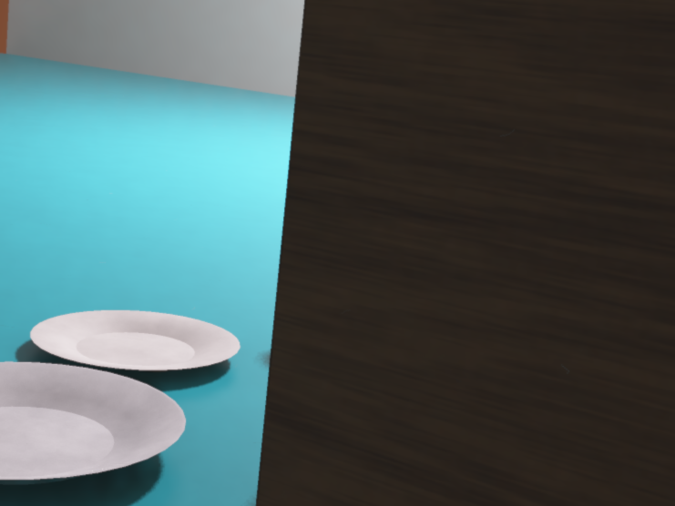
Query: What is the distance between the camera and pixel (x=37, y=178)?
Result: Maybe 199.9 cm.
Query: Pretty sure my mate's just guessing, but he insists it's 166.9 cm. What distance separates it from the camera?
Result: 199.9 cm or so.
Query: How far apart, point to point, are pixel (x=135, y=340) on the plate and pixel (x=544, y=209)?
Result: Estimated: 71.8 cm.
